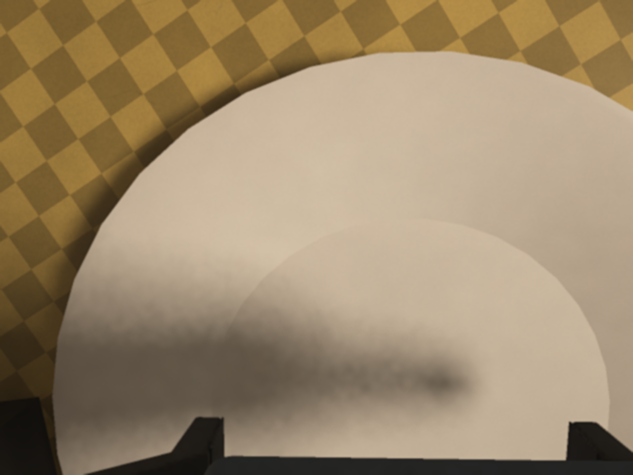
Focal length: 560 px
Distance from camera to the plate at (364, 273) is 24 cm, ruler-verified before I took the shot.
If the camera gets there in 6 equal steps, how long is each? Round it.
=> 4 cm.
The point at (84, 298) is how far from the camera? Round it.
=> Approximately 23 cm.
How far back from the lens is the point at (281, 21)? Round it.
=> Approximately 23 cm.
